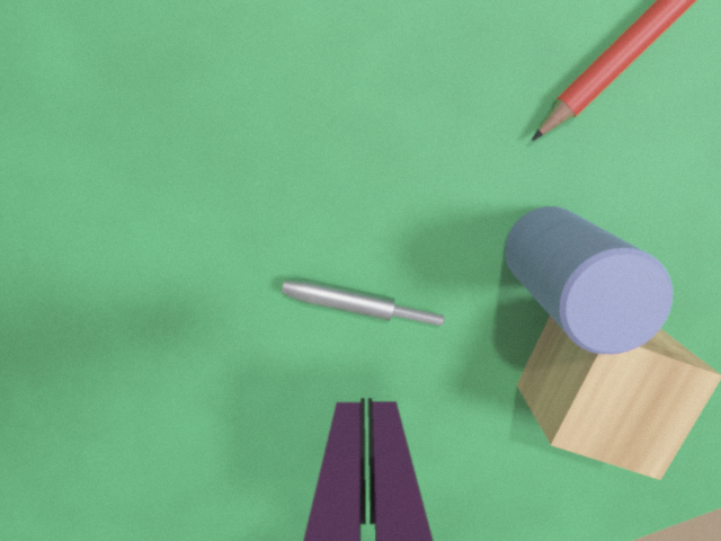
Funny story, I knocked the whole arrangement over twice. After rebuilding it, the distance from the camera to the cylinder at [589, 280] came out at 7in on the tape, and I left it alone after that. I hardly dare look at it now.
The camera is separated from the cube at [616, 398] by 8in.
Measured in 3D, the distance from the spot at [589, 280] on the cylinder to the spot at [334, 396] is 5in.
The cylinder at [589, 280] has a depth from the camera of 7in.
